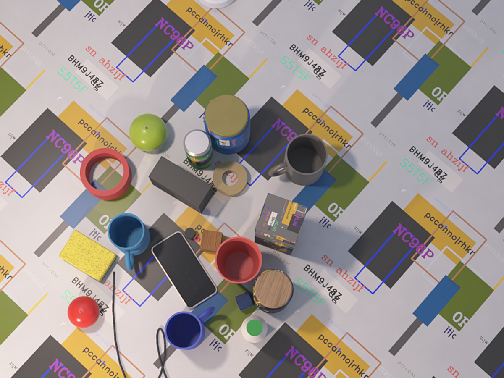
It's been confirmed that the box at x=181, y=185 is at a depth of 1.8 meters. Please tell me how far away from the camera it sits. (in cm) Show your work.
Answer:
Depth ~ 180.0 cm (from the question)
Answer: 180.0 cm
